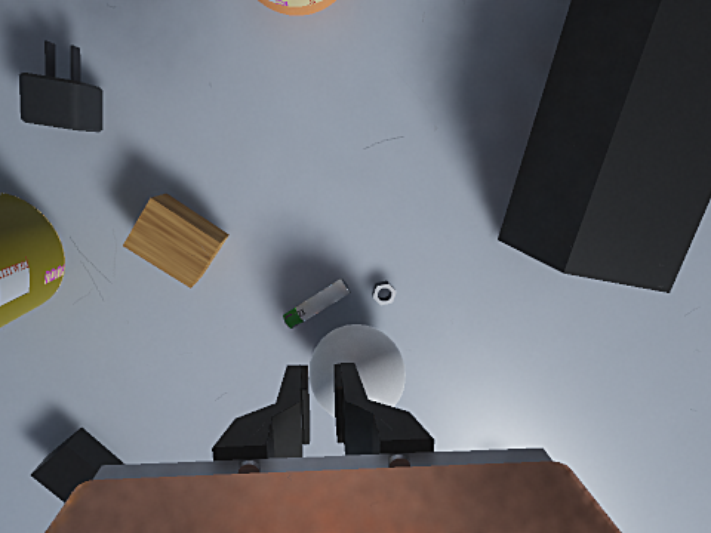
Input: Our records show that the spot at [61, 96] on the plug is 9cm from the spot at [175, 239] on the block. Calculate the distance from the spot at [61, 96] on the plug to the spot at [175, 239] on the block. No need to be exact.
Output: 9cm, going by the figure you gave.
